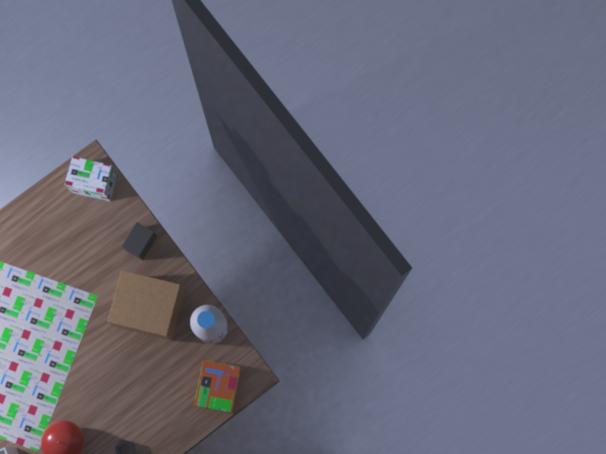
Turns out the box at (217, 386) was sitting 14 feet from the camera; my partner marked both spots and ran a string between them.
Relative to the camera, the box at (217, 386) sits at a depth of 14 feet.
